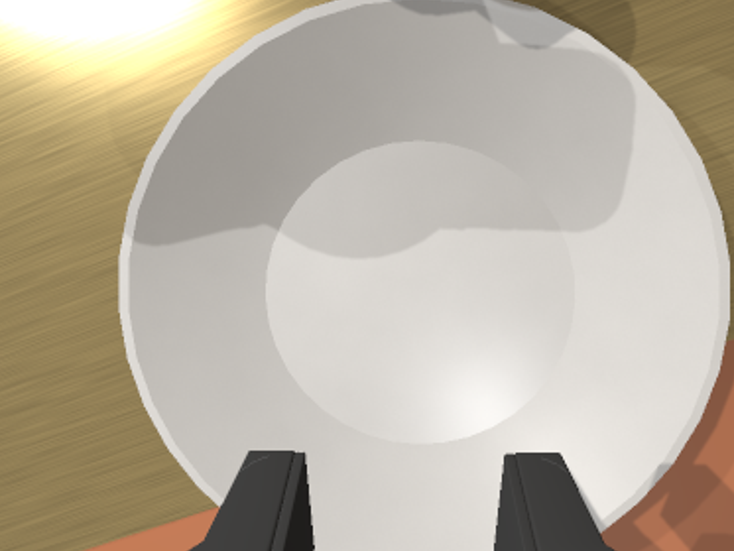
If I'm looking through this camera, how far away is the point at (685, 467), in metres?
0.191

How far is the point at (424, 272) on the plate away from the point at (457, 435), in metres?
0.057

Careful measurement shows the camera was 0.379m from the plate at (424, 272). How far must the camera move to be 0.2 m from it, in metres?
0.179

